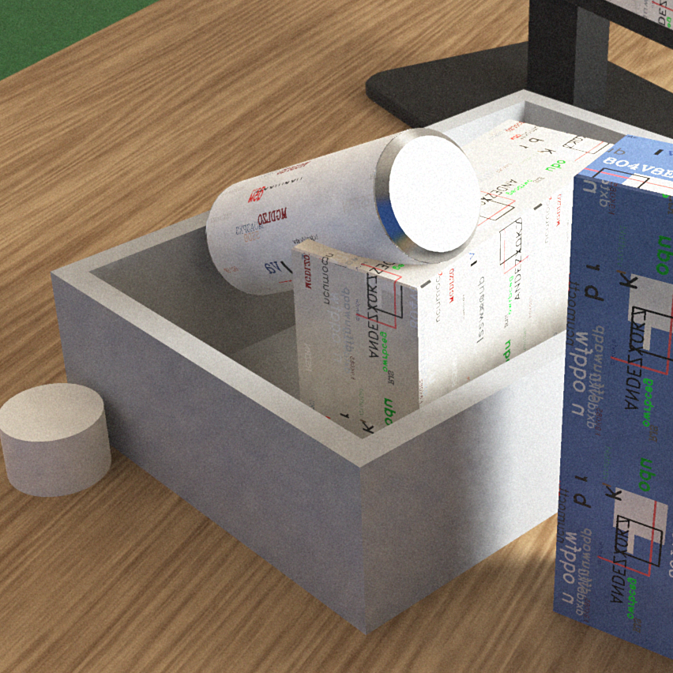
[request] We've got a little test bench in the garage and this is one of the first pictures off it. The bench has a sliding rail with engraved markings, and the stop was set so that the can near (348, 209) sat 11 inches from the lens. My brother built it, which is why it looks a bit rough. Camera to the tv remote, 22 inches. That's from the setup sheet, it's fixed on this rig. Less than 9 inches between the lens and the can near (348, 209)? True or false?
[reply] false
